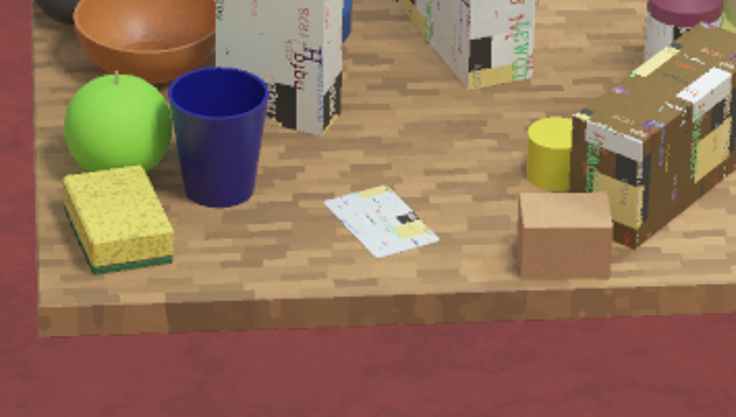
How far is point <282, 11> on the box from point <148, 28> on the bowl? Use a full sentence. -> Measured point to point, point <282, 11> on the box and point <148, 28> on the bowl are 0.19 m apart.
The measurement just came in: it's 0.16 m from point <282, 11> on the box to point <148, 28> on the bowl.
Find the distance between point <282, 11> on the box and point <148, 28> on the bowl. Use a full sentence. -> As the crow flies, point <282, 11> on the box to point <148, 28> on the bowl is 0.16 m.
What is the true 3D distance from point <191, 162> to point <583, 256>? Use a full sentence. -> The vector from point <191, 162> to point <583, 256> has a length of 0.25 m.
